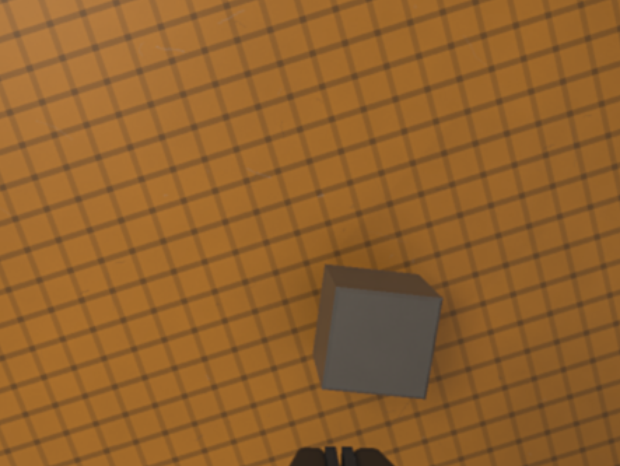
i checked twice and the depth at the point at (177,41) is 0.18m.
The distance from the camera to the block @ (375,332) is 0.17m.
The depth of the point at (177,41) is 0.18m.
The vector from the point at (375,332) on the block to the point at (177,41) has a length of 0.09m.
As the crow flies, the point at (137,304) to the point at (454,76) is 0.11m.
